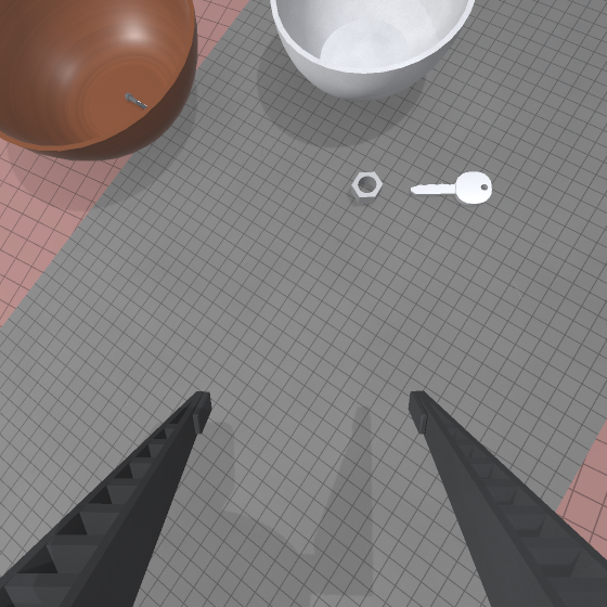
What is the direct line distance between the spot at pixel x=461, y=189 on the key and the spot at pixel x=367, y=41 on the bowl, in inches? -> 4.7 in.
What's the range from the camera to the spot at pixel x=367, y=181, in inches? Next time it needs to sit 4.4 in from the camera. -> 7.8 in.
